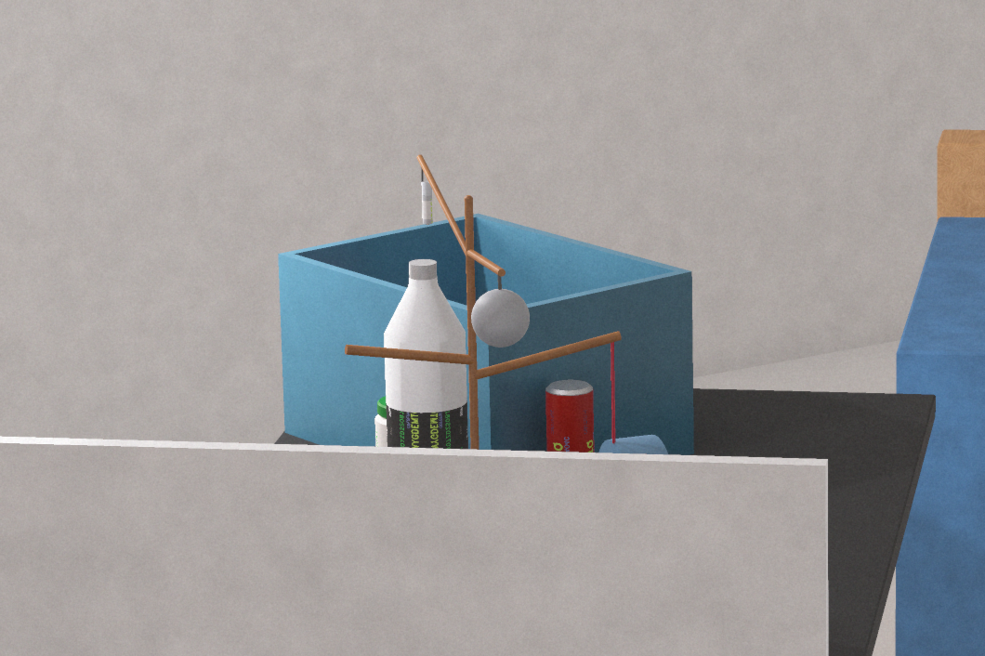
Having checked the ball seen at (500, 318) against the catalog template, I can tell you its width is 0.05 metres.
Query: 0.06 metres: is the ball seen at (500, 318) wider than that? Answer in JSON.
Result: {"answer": false}
